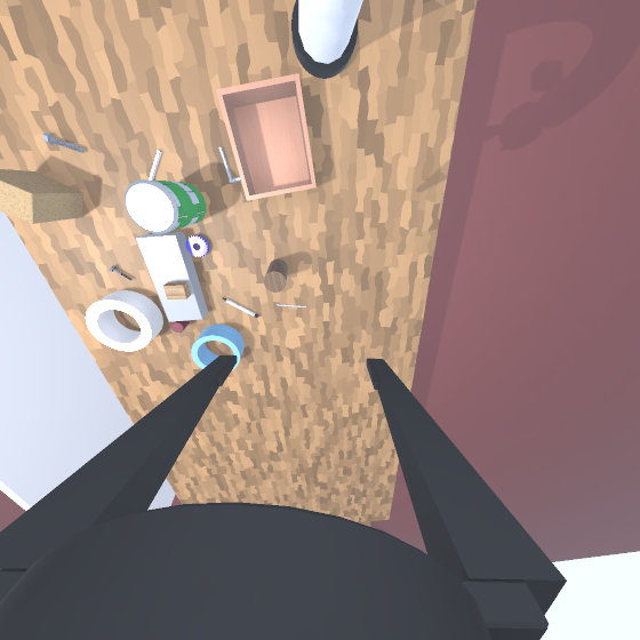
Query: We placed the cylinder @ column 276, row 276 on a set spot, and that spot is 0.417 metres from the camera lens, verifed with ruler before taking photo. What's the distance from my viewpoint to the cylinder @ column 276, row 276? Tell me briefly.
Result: 0.417 metres from the camera.
